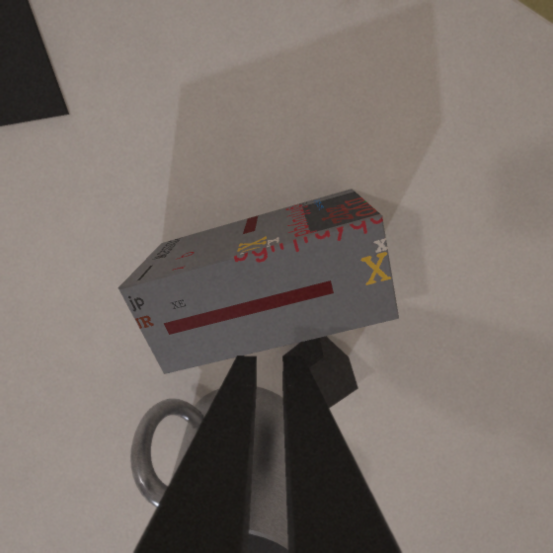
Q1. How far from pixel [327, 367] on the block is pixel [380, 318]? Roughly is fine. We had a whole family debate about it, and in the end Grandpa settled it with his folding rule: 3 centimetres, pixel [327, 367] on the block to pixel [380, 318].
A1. 3 centimetres

